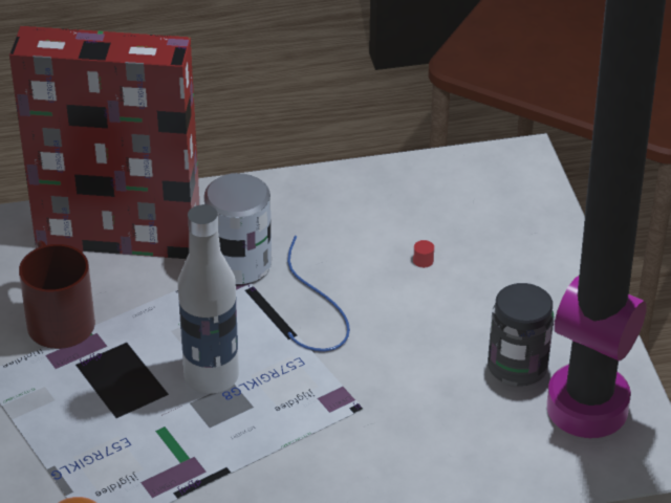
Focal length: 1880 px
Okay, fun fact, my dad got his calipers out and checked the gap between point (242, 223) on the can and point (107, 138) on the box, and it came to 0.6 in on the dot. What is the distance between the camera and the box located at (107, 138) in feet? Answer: approximately 6.8ft
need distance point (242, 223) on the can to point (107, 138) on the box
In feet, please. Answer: That 0.6 in doesn't fit this picture. I'd estimate 0.6ft.
